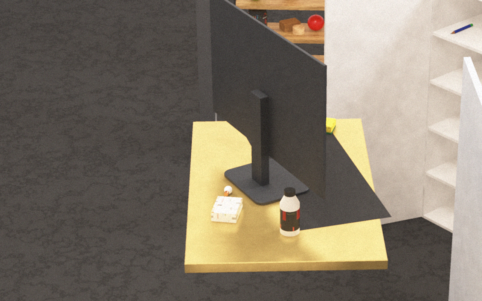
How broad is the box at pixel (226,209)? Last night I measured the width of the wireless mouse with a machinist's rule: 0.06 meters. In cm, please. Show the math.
Depth ~ 359.2 cm
Endpoints: (212, 208), (240, 210)
Size in the image = sqrt((240 - 212)**2 + (210 - 208)**2) = 28 px
Focal length ~ 1340 px
Physical size = depth * size in the image / focal length = 359.2 * 28 / 1340 = 7.5 cm
